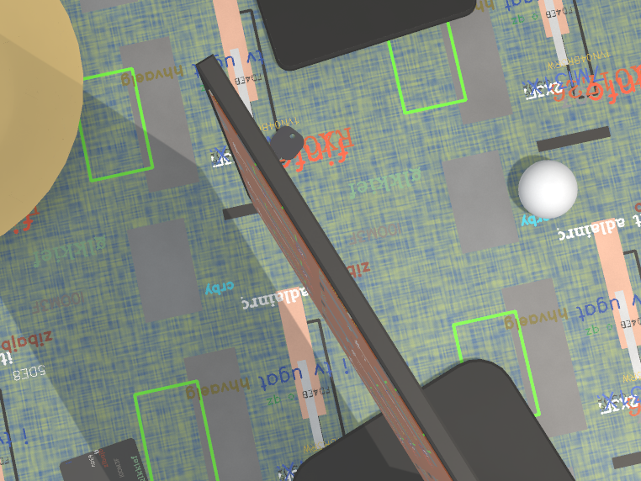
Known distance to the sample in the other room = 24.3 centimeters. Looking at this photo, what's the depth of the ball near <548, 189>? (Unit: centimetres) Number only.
91.5
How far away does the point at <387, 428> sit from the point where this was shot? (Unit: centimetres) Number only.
92.6
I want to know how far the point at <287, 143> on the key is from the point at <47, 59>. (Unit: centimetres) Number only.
17.6
